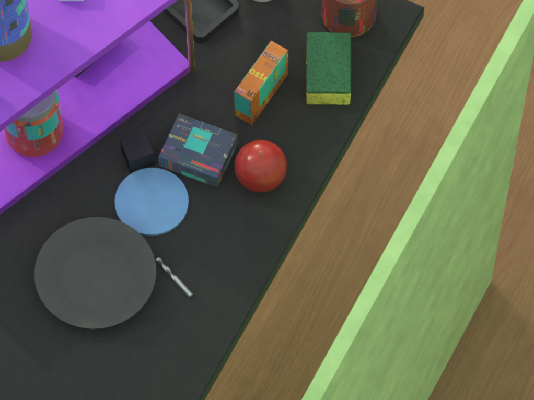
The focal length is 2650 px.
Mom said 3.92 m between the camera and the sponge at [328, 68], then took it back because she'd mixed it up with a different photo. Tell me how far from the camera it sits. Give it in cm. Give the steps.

Real size ≈ 5.8 cm
Opposite edges: (306, 68), (350, 68)
Size in the image = 350 − 306 = 44 px
Distance from the camera = focal length × real size ÷ size in the image = 2650 × 5.8 ÷ 44 = 349.3 cm
